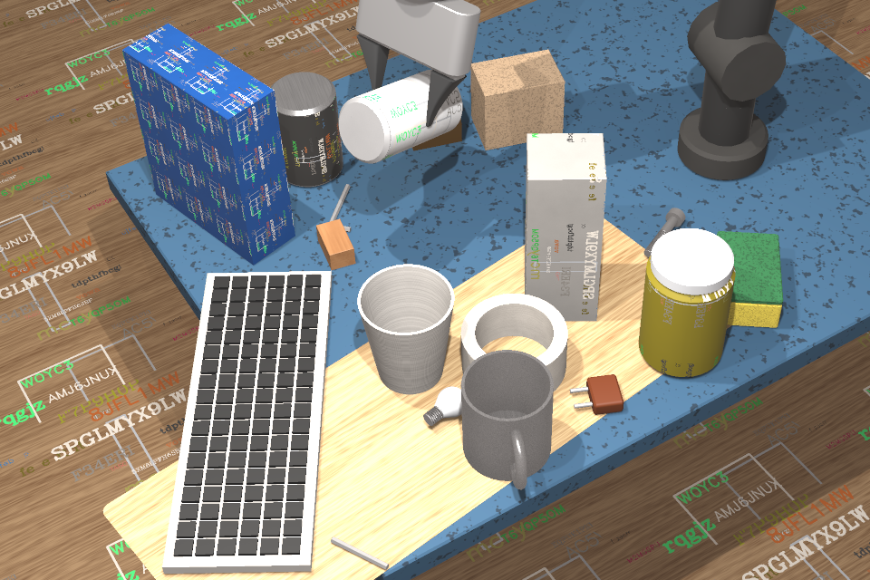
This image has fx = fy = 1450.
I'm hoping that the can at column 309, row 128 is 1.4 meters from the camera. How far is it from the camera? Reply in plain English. The can at column 309, row 128 is at a depth of 1.55 meters.
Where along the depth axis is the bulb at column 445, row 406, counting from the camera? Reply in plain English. The bulb at column 445, row 406 is at a depth of 1.36 meters.
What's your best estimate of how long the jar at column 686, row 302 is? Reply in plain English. The span of the jar at column 686, row 302 along its longest direction is 0.15 meters.
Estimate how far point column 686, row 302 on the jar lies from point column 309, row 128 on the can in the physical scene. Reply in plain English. Straight-line distance, point column 309, row 128 on the can to point column 686, row 302 on the jar: 0.47 meters.
